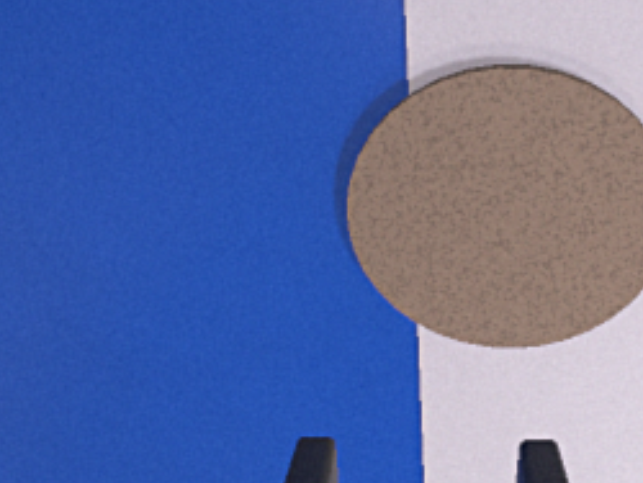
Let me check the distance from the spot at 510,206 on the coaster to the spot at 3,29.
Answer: 166 mm.
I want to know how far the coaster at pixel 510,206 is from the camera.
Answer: 241 mm.
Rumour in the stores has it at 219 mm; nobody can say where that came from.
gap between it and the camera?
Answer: 241 mm.
